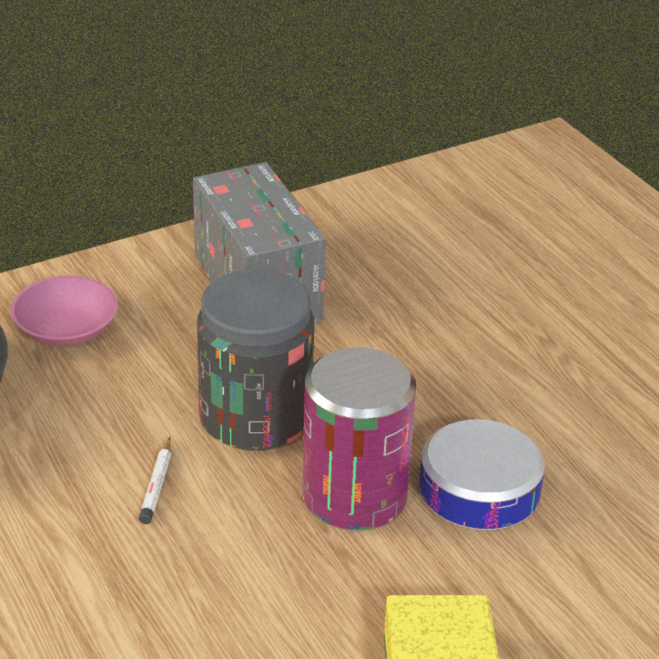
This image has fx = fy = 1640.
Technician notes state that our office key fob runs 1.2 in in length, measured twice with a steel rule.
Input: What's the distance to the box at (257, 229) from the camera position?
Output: 50.6 in
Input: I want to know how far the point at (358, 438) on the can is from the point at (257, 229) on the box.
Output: 10.5 in
